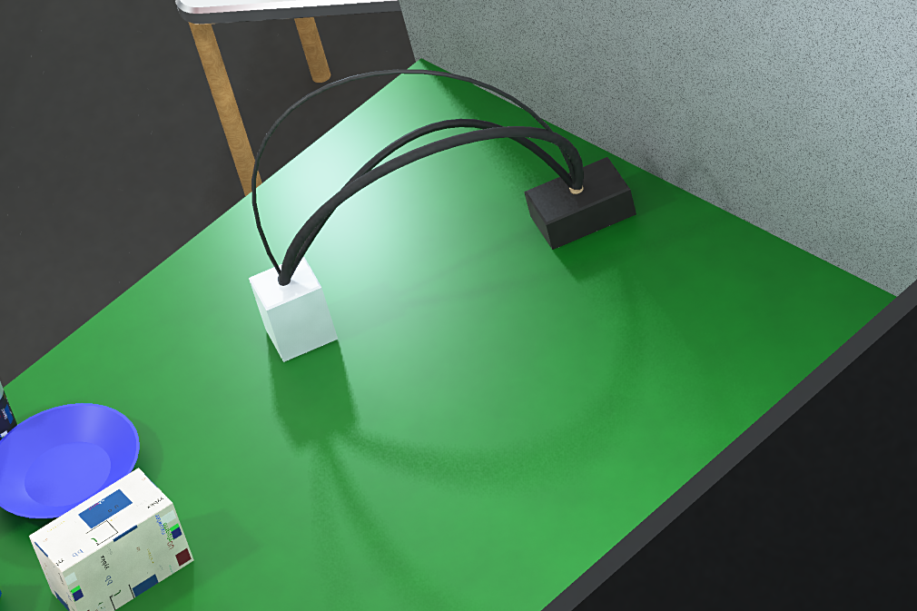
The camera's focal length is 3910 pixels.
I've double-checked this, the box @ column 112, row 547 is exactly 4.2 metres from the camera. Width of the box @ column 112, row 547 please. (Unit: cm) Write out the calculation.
Distance = 420.0 cm (given)
Edges: (50, 586), (174, 509)
Apparent size = √((174 - 50)² + (586 - 509)²) = 146 px
Physical size = distance × apparent size / focal length = 420.0 × 146 / 3910 = 15.7 cm
